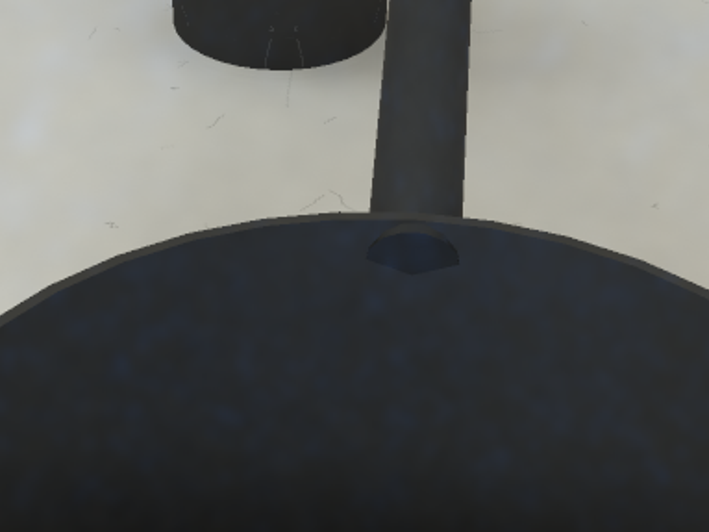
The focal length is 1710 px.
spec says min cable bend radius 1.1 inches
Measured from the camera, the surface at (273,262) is 15.3 inches away.
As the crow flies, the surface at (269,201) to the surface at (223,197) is 0.6 inches.
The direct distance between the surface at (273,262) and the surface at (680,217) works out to 9.7 inches.
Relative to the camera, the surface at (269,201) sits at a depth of 23.5 inches.
